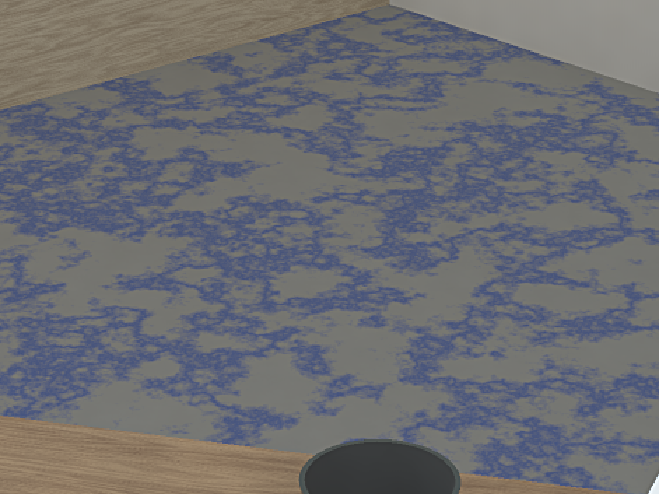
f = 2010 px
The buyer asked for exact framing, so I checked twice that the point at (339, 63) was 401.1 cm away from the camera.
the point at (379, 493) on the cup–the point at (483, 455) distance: 150.7 cm.
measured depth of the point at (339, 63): 401.1 cm.
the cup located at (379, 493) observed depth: 110.6 cm.
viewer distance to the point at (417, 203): 335.9 cm.
